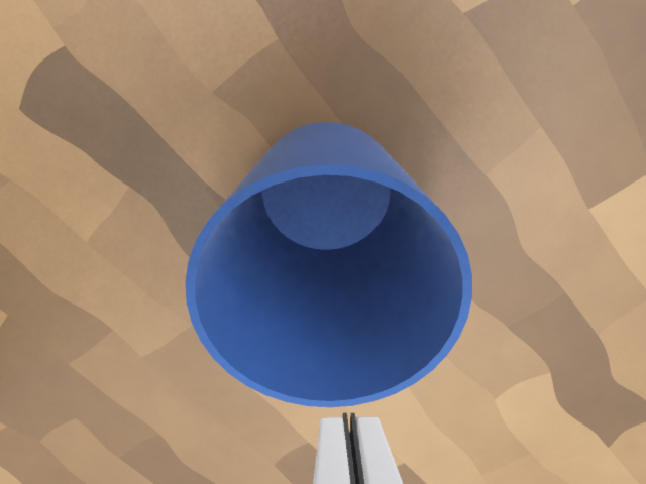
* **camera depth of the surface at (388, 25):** 9 inches
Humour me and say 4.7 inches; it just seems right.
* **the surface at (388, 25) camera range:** 9 inches
